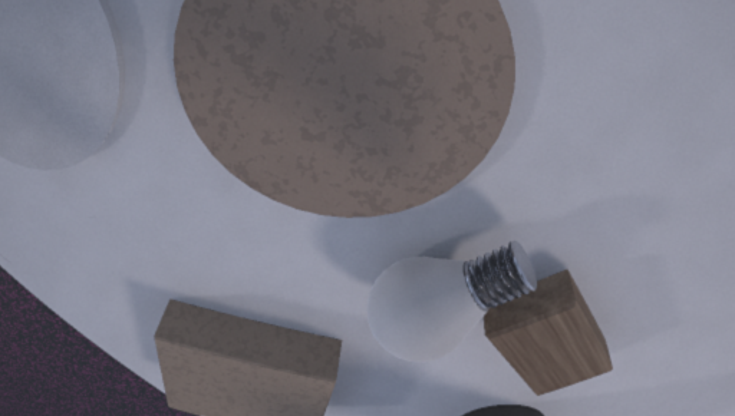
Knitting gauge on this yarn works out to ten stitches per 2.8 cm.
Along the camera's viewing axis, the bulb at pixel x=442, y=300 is 14.7 cm out.
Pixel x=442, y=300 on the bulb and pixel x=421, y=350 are 1.7 cm apart.
